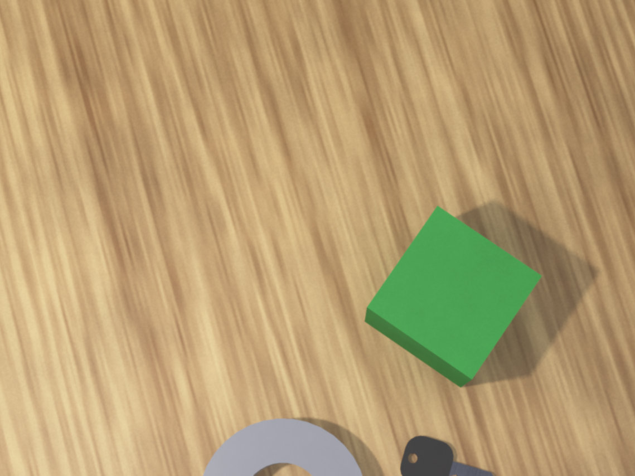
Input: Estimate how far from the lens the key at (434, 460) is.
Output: 53.4 cm.
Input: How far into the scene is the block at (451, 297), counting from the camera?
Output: 50.1 cm.
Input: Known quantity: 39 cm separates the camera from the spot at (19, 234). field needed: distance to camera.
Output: 39 cm.
